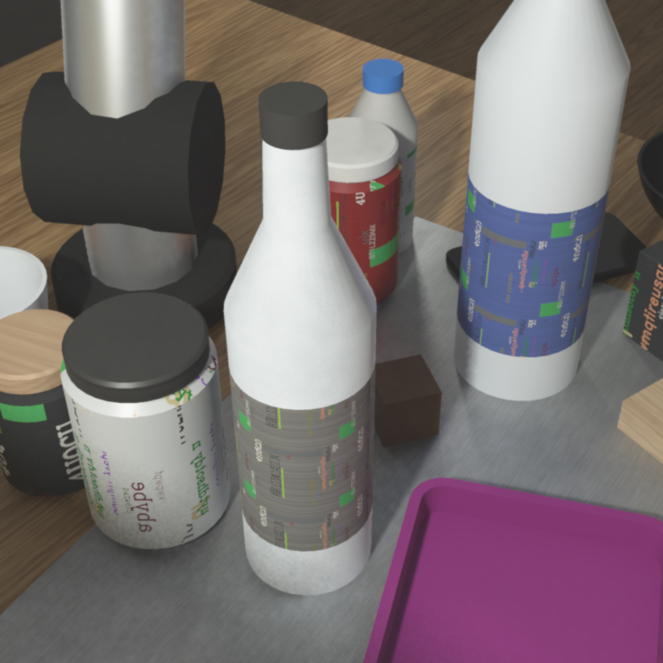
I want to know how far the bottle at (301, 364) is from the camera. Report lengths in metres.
0.541 metres
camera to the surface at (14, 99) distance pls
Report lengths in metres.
1.107 metres
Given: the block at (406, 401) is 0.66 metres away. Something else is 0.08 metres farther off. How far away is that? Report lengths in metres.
0.74 metres
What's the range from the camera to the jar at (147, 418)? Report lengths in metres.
0.553 metres
